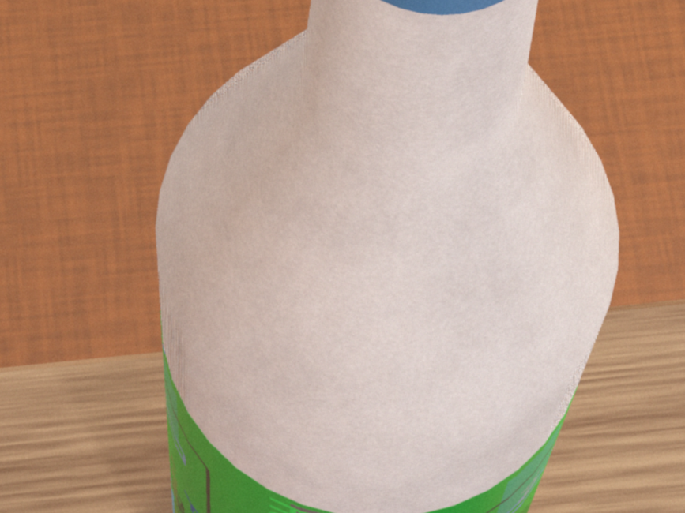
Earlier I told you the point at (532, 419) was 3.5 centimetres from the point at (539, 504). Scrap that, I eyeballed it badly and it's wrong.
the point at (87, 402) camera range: 56.8 centimetres.
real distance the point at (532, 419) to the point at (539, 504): 18.4 centimetres.
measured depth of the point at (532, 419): 38.3 centimetres.
